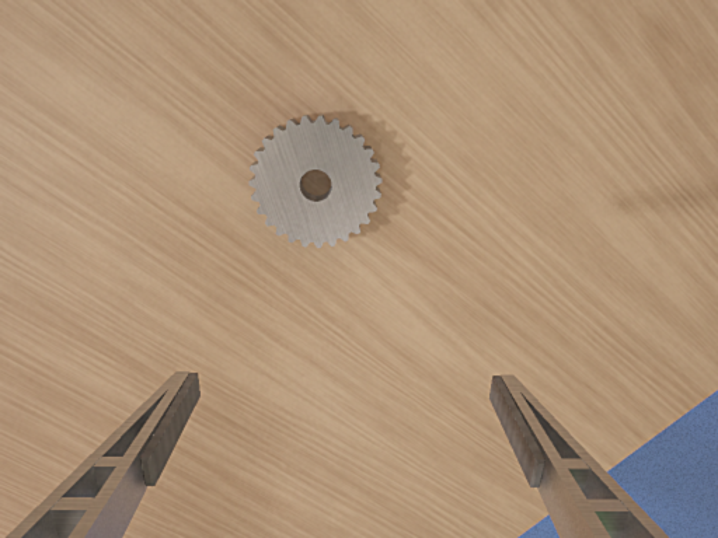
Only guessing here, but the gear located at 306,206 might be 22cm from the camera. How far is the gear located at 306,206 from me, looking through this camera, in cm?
18.9cm
